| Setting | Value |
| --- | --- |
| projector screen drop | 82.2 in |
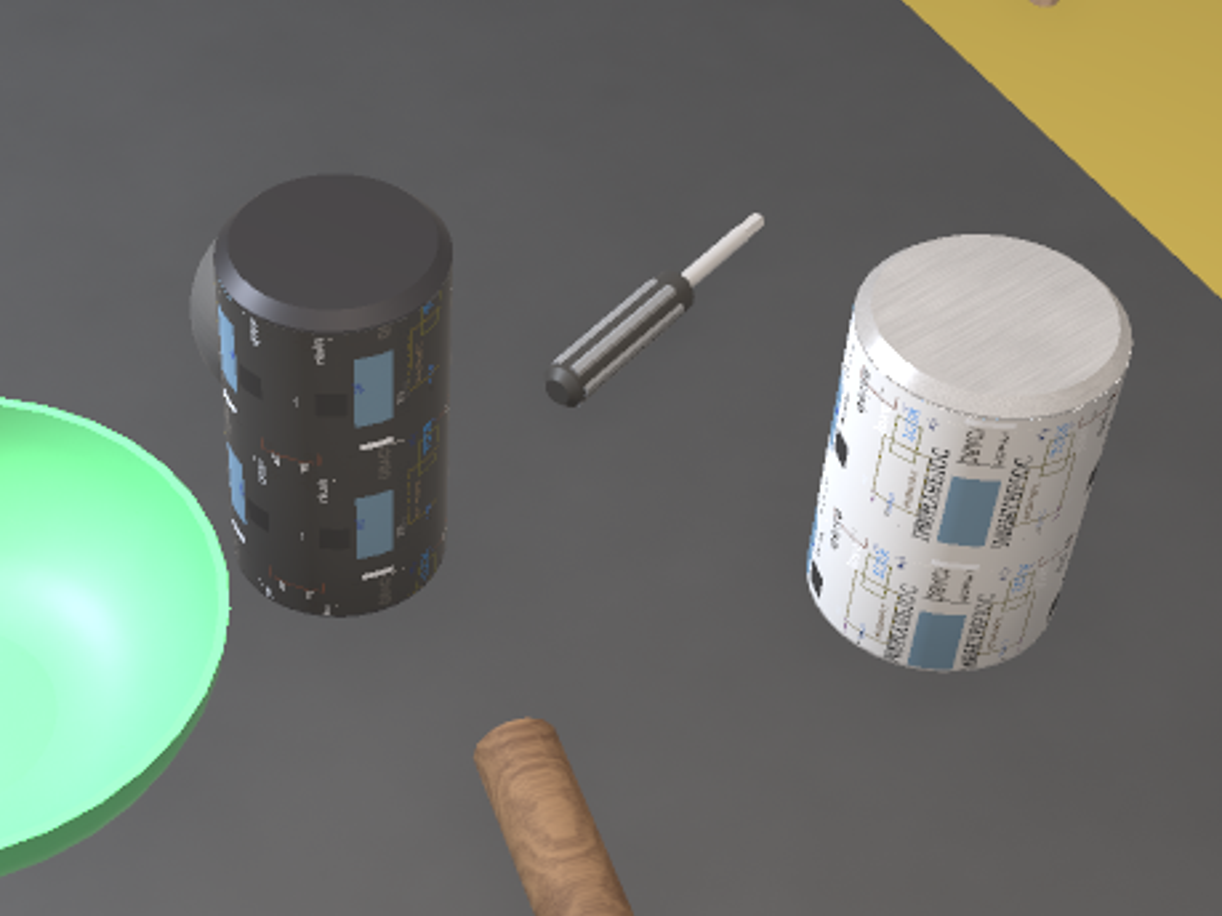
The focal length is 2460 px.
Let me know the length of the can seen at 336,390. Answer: 5.2 in
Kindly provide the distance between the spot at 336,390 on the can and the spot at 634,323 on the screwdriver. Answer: 6.8 in
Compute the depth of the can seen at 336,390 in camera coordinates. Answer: 26.4 in
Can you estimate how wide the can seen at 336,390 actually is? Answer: 2.5 in
